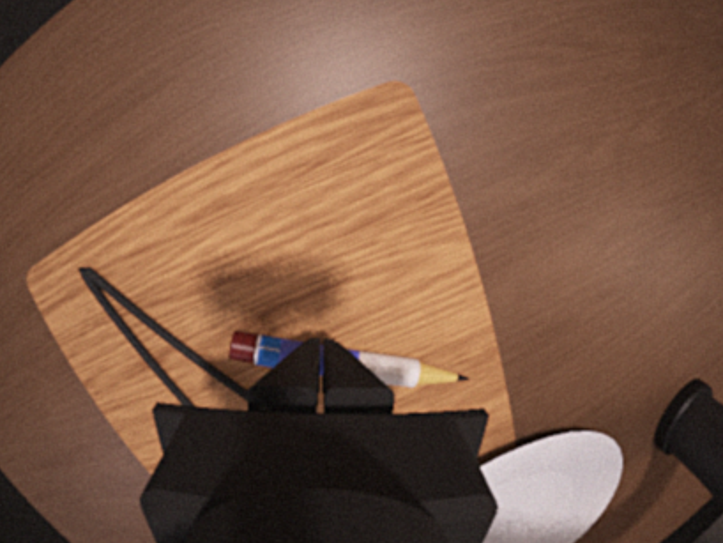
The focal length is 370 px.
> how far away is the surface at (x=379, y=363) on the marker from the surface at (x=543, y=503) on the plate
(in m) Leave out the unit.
0.254
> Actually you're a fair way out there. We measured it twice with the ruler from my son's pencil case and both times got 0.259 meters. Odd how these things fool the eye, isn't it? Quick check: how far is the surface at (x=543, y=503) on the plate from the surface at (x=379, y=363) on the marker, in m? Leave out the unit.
0.259
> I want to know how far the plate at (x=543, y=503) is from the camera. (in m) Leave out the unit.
0.29
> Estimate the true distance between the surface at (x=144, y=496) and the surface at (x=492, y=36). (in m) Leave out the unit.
0.26
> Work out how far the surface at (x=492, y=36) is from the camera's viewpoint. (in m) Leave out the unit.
0.183
